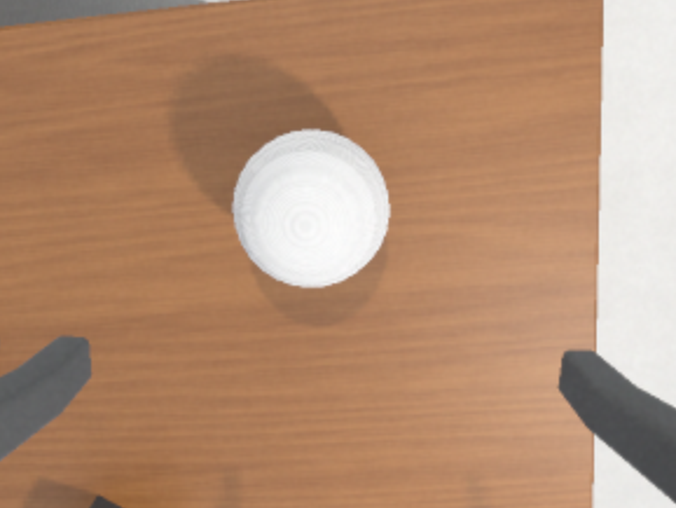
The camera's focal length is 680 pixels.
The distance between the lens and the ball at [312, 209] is 260mm.
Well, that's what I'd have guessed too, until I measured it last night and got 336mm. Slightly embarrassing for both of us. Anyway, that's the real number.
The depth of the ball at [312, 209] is 336mm.
